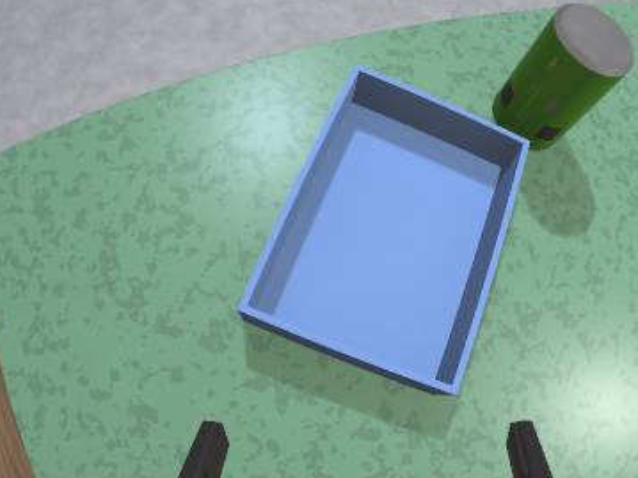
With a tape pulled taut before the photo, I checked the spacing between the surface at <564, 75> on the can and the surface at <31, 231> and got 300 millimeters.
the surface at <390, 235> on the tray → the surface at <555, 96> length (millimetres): 118
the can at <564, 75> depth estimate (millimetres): 221
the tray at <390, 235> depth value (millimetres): 265
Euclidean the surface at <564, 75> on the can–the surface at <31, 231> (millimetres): 300
